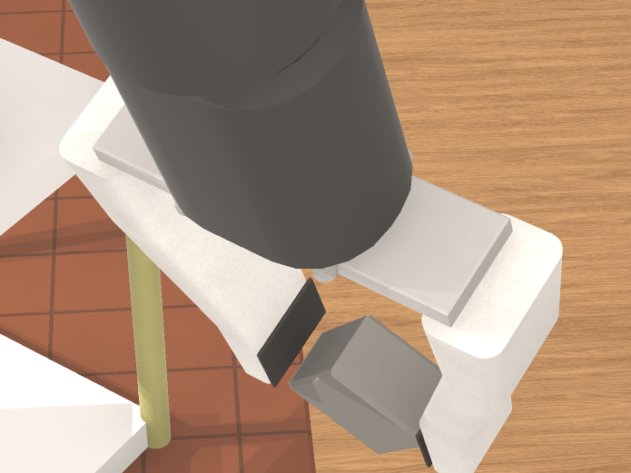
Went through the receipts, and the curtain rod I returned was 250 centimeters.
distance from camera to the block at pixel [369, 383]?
Approximately 44 centimeters.
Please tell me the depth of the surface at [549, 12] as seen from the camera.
It's 262.8 centimeters away.
